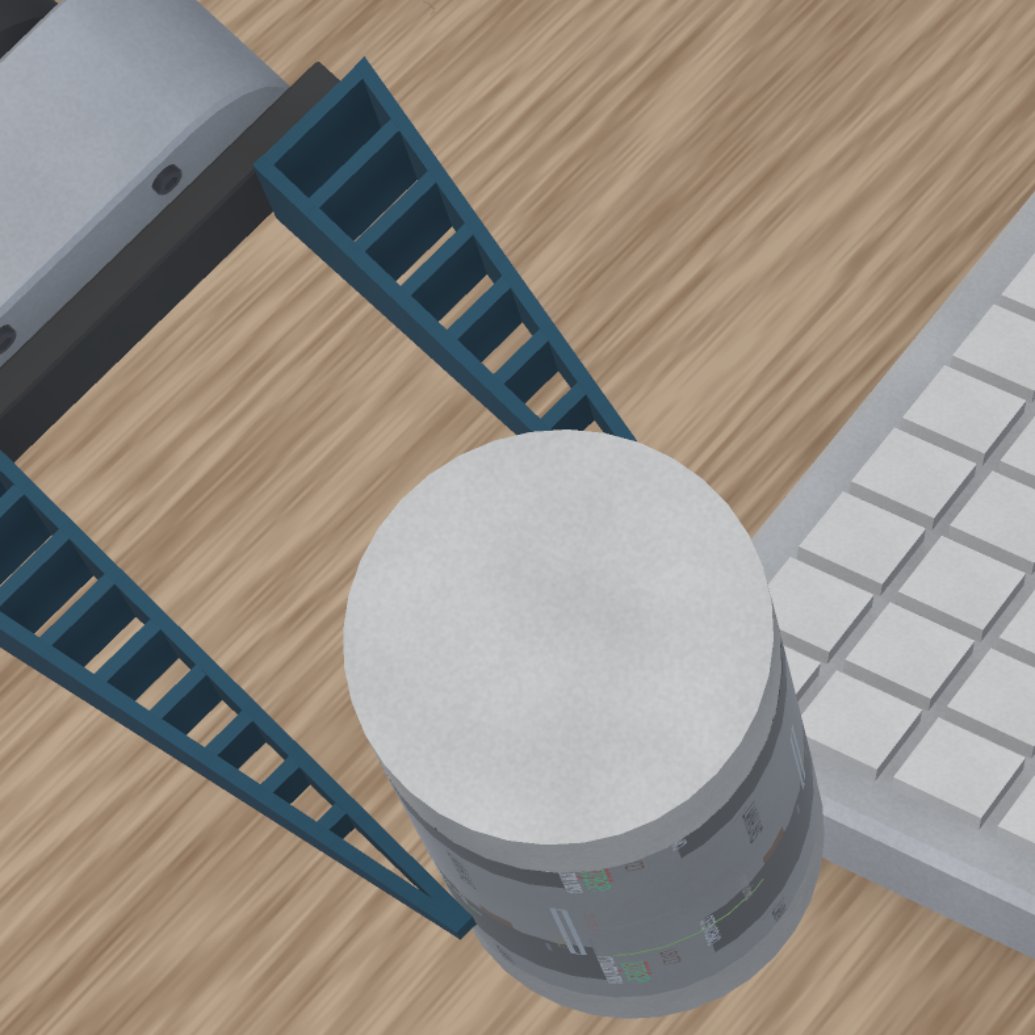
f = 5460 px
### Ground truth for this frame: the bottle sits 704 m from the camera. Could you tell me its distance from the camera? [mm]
It looks closer to 704 mm, so I'd double-check that 704 m.

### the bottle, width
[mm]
The bottle: about 53 mm.

